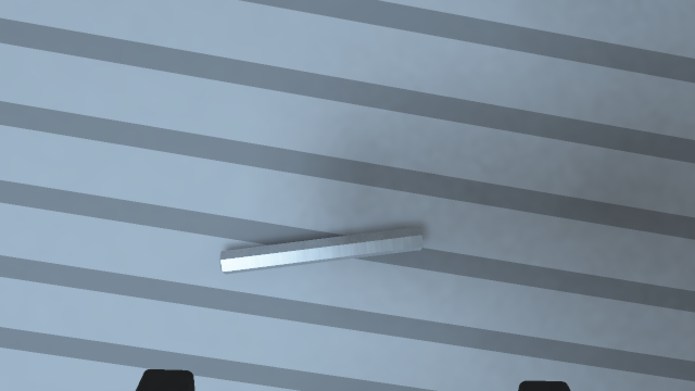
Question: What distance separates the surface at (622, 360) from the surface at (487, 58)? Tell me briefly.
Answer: Roughly 0.141 m in a straight line.

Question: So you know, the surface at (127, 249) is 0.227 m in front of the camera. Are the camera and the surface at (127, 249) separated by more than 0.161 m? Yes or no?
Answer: Yes.

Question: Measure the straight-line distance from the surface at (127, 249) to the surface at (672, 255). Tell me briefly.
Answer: Straight line: 0.223 m.

